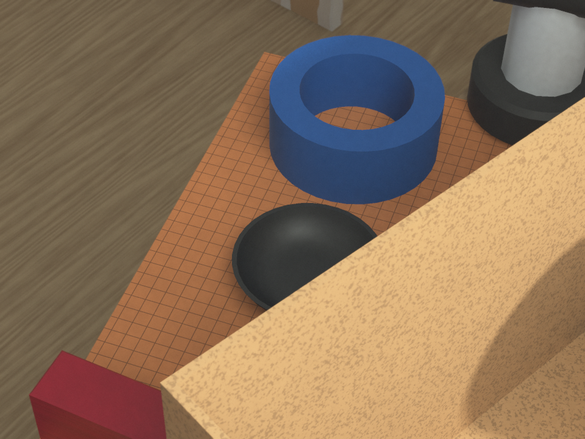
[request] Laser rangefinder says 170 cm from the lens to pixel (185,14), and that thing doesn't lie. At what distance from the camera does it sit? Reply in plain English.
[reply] The camera is separated from pixel (185,14) by 170 cm.
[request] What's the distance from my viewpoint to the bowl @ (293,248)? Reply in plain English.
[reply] Along the camera's viewing axis, the bowl @ (293,248) is 55.6 cm out.
